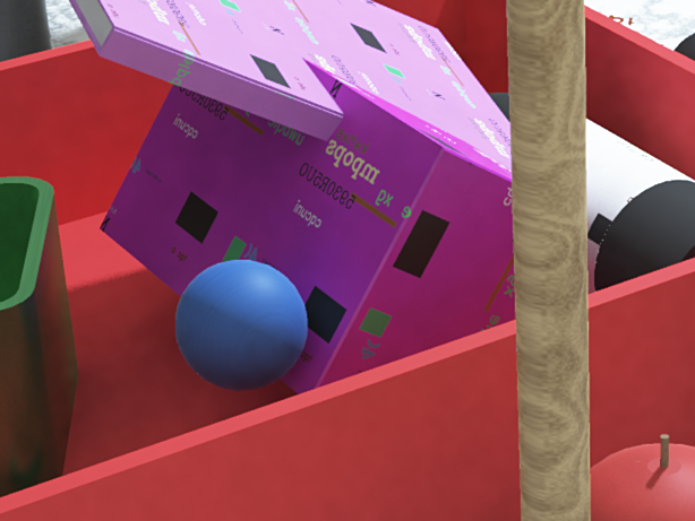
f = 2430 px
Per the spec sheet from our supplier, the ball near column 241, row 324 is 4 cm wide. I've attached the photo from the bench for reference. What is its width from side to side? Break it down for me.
Real span = 4.0 cm (from the question)
No estimate is needed, so the answer is 4.0 cm.
